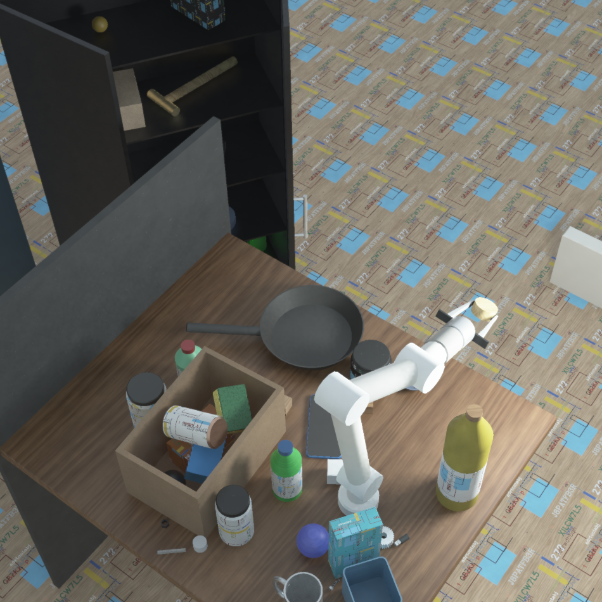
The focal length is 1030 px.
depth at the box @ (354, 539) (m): 1.92
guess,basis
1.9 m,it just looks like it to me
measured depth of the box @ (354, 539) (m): 1.92
